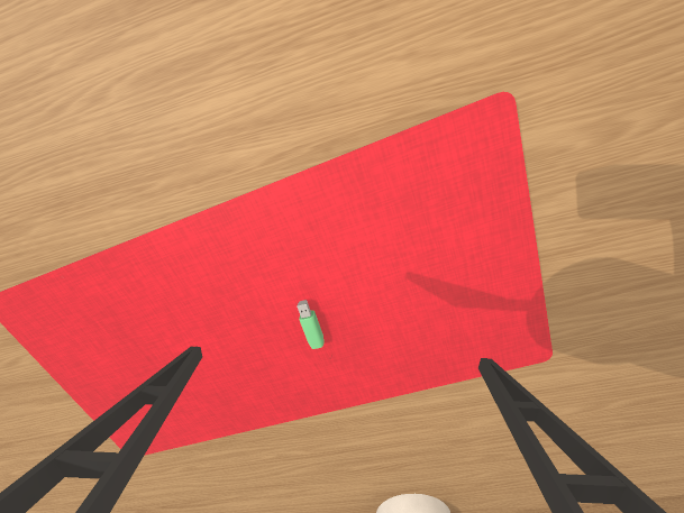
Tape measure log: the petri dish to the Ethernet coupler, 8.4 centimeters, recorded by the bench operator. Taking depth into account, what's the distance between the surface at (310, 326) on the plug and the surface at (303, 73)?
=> 18.2 centimeters.
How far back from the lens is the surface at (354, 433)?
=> 31.5 centimeters.
